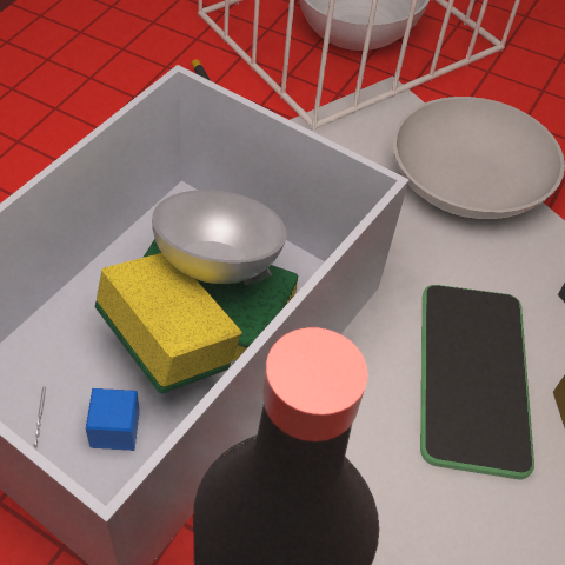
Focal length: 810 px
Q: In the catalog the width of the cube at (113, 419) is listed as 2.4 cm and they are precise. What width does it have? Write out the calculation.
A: Real size = 2.4 cm (your figure)
So the width is 2.4 cm.
